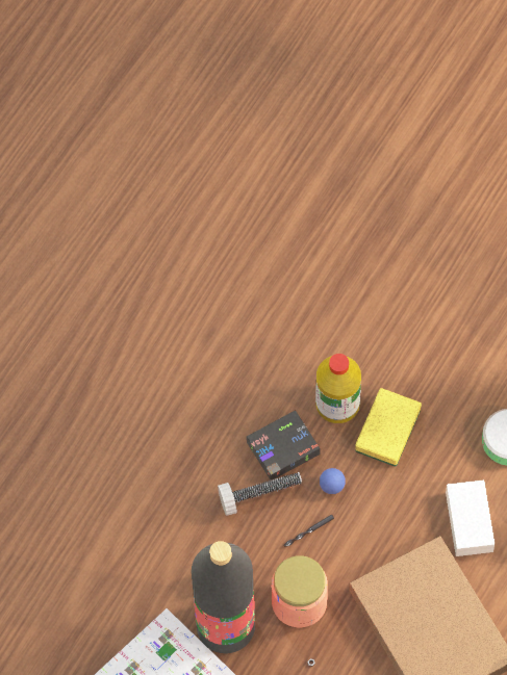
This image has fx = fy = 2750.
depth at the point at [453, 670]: 405 centimeters
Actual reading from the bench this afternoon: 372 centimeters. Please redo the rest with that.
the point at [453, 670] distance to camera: 372 centimeters
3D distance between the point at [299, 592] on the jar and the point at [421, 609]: 18 centimeters
